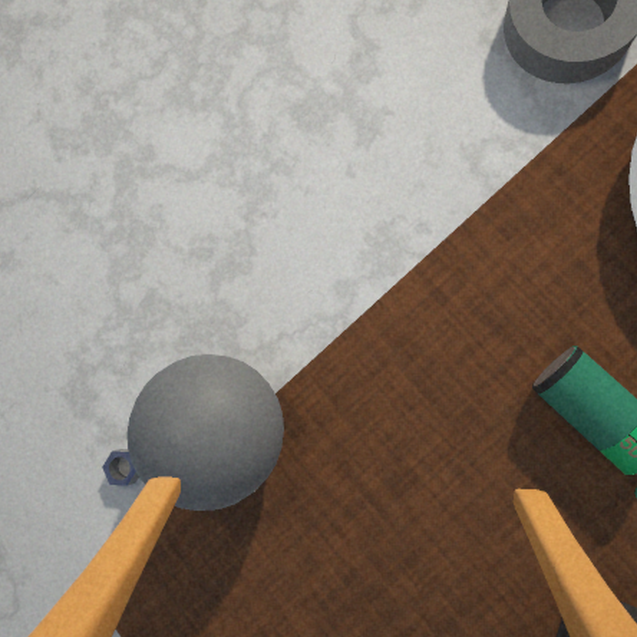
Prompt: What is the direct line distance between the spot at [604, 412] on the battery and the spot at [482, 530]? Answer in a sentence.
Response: The vector from the spot at [604, 412] on the battery to the spot at [482, 530] has a length of 0.075 m.

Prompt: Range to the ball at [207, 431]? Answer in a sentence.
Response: The range from the camera to the ball at [207, 431] is 0.209 m.

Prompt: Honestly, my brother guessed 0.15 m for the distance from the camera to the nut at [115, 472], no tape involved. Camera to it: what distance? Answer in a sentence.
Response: In camera coordinates, the nut at [115, 472] has a depth of 0.277 m.

